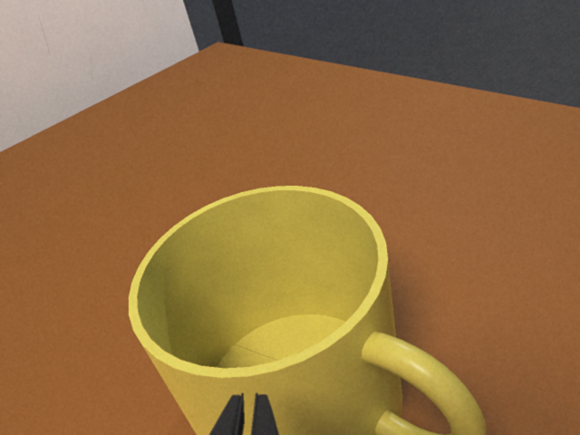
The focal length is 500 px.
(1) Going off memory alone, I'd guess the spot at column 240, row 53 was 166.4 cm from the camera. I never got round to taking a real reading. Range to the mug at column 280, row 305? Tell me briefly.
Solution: It's about 24.9 cm away.
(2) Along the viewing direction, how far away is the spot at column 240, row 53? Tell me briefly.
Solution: Maybe 58 cm.
